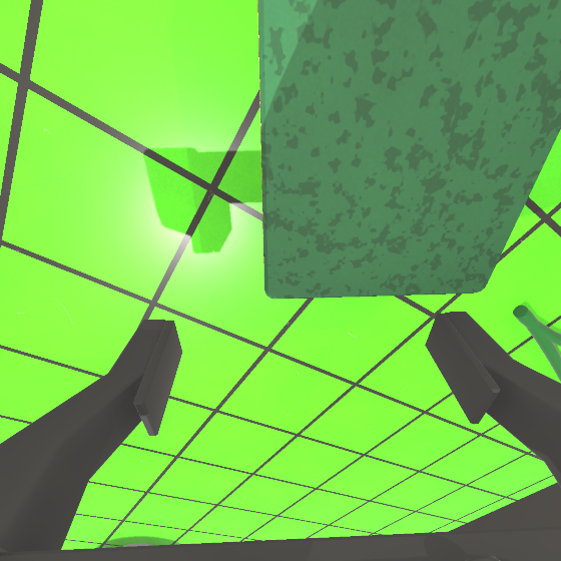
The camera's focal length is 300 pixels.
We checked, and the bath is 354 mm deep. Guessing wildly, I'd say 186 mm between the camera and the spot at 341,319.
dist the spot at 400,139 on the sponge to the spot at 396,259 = 32 mm
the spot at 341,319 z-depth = 144 mm
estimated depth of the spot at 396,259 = 86 mm
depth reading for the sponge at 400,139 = 68 mm
